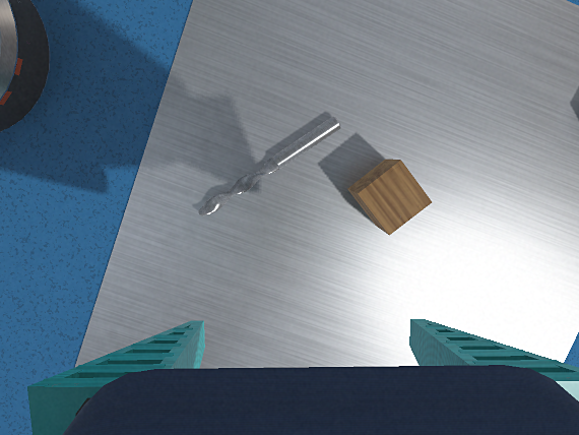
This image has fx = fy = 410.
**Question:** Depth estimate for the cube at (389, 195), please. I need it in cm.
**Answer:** About 19.6 centimetres.

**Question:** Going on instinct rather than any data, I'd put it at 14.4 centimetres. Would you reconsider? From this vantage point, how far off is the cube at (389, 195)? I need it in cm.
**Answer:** About 19.6 centimetres.

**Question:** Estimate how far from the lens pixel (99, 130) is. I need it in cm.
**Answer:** About 21.1 centimetres.

